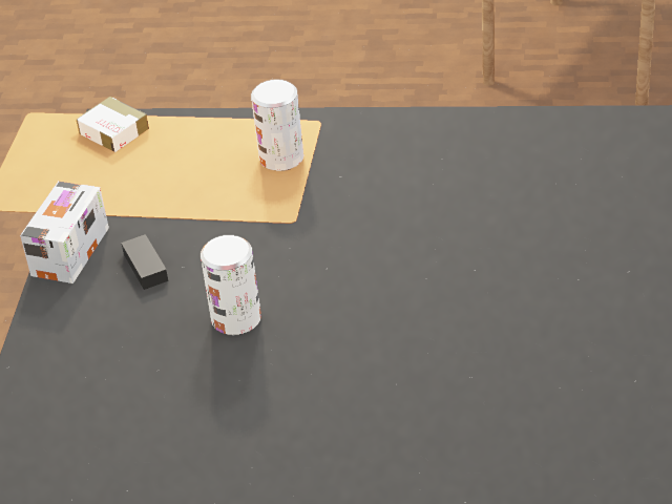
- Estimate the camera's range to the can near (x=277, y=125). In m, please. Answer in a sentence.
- In camera coordinates, the can near (x=277, y=125) has a depth of 2.26 metres.
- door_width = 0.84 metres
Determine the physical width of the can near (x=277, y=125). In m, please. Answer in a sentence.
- The physical width of the can near (x=277, y=125) comes out to 0.06 metres.
